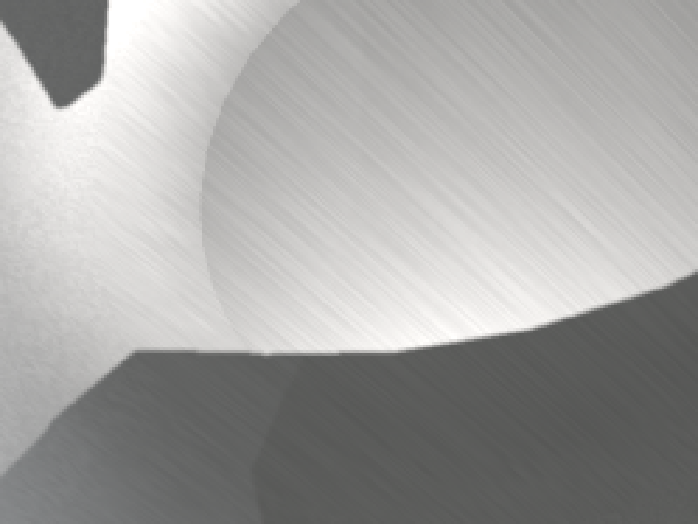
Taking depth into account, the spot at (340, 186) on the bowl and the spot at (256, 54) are 1.7 centimetres apart.
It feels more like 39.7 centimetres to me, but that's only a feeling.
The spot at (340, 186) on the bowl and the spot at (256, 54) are 1.7 centimetres apart.
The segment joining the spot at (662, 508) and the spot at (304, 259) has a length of 5.5 centimetres.
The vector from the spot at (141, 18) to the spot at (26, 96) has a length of 1.4 centimetres.
